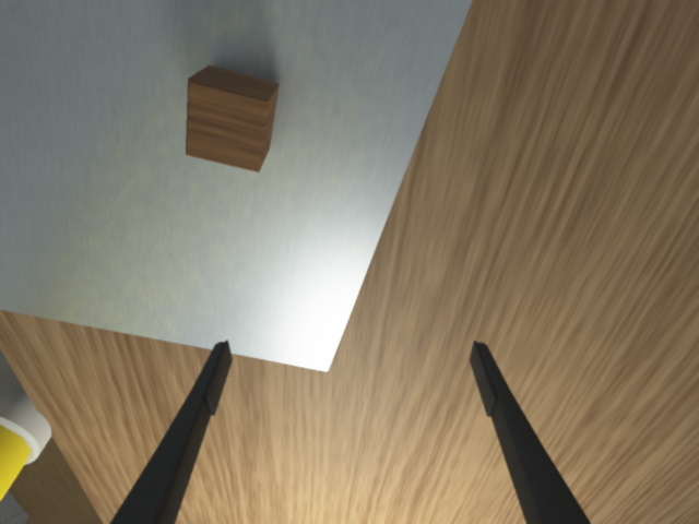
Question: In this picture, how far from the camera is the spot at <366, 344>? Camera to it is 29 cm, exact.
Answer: 29 cm

